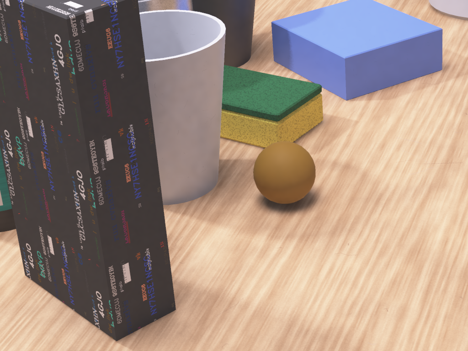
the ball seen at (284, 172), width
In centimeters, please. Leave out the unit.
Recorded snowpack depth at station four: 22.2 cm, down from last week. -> 3.9
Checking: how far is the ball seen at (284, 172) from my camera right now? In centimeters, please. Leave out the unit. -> 69.6
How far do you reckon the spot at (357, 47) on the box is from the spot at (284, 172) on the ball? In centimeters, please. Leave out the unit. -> 19.6
